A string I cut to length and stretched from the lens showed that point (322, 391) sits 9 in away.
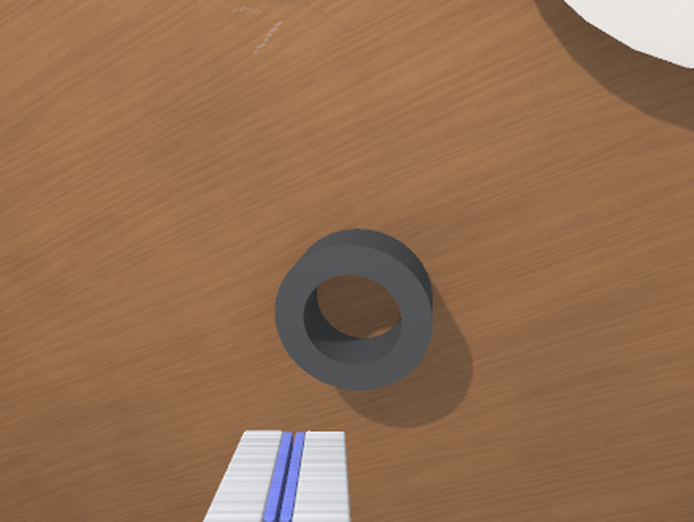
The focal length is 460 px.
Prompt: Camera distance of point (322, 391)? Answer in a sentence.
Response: Point (322, 391) sits 9 in from the camera.

